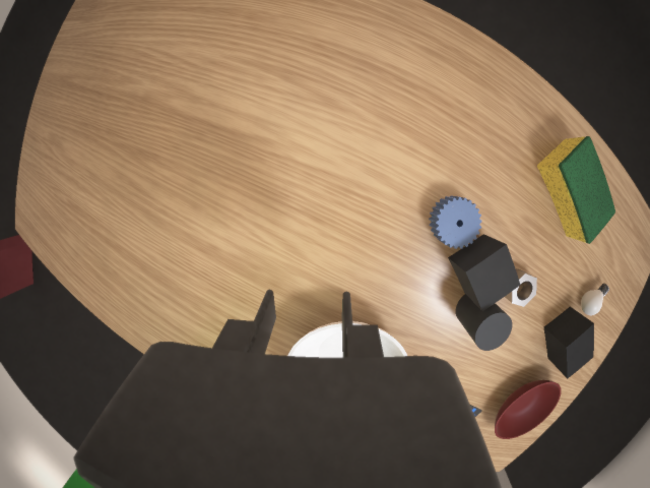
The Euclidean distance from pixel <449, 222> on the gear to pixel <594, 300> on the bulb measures 23.1 centimetres.
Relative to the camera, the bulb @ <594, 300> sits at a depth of 20.1 centimetres.
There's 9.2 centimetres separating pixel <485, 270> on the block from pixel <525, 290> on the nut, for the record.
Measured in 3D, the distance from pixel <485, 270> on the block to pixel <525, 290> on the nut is 9.2 centimetres.
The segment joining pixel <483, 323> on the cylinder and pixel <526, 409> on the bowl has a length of 24.7 centimetres.
